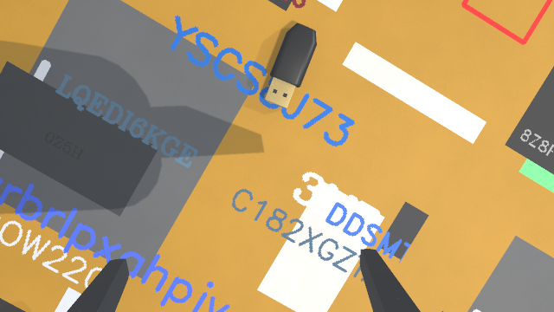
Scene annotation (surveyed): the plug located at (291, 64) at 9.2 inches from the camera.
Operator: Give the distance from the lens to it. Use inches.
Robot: 9.2 inches.
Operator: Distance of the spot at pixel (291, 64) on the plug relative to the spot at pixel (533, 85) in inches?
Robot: 5.7 inches.
